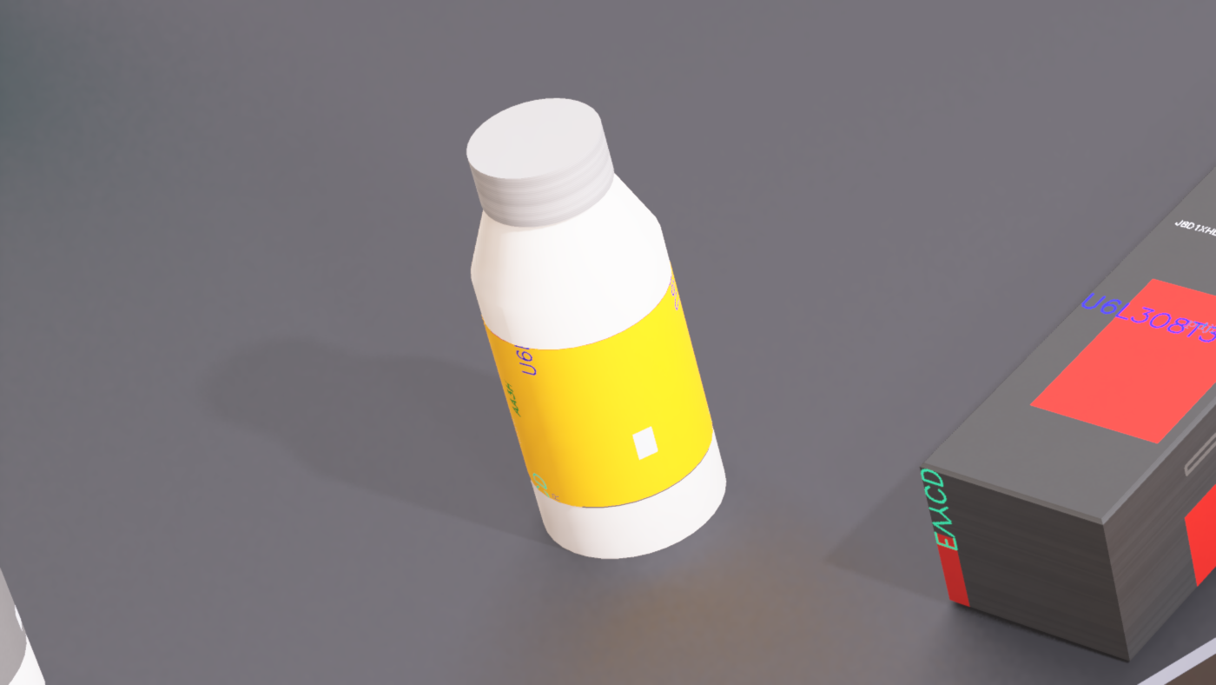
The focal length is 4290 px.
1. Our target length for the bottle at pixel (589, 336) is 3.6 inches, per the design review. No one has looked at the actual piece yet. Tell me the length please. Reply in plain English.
Maybe 4.2 inches.
